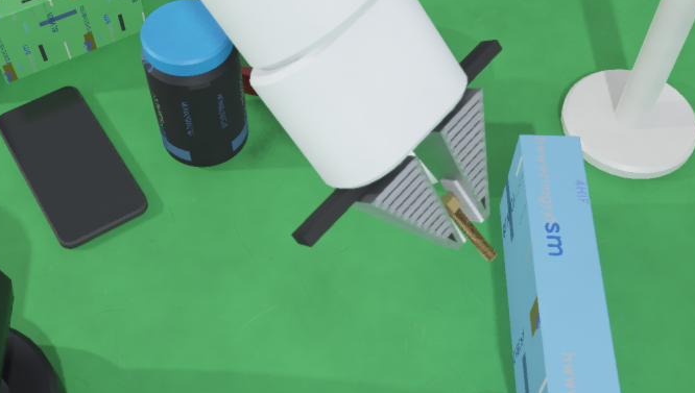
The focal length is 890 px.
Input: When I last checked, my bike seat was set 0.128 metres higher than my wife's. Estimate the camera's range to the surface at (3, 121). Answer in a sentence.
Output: Along the camera's viewing axis, the surface at (3, 121) is 0.703 metres out.
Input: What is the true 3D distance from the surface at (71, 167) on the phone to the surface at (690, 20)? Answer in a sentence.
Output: The surface at (71, 167) on the phone and the surface at (690, 20) are 0.462 metres apart.
